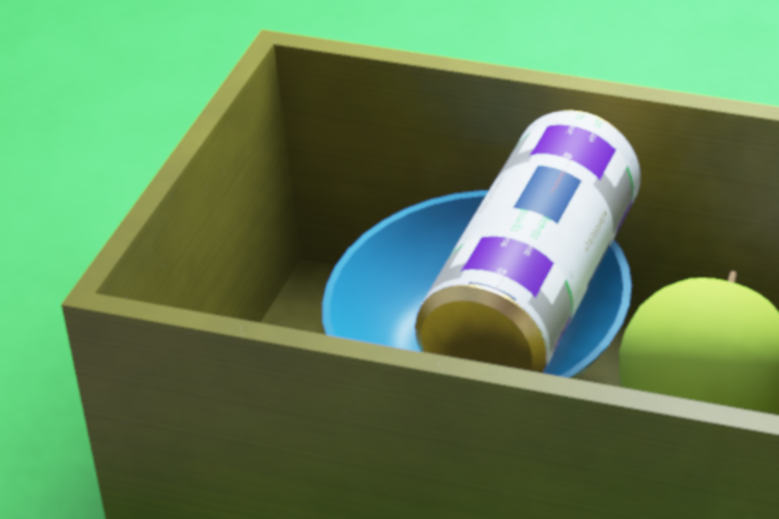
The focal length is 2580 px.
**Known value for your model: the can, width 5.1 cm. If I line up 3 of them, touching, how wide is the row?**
15.3 cm.

